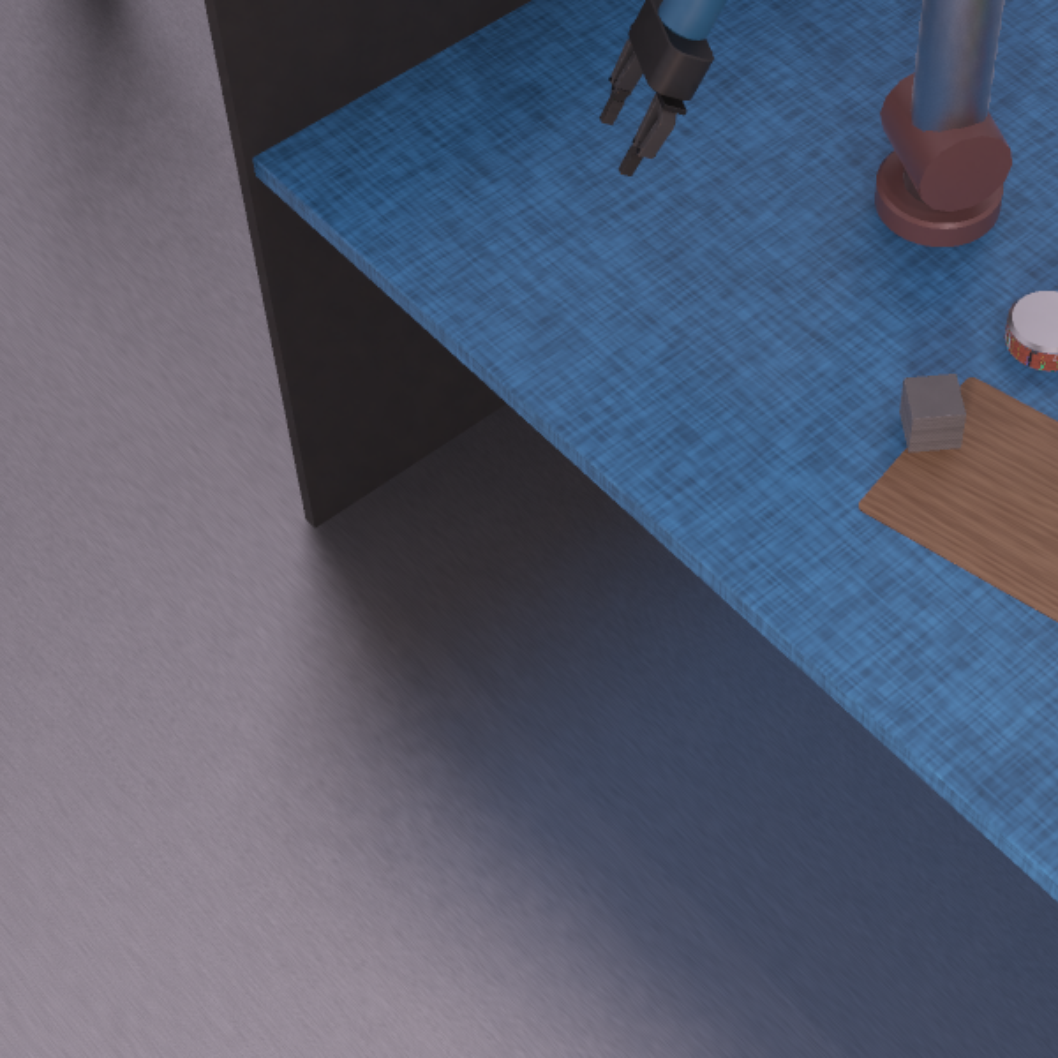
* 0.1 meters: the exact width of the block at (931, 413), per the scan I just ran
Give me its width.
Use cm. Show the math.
True size = 10.0 cm (given)
Answer: 10.0 cm
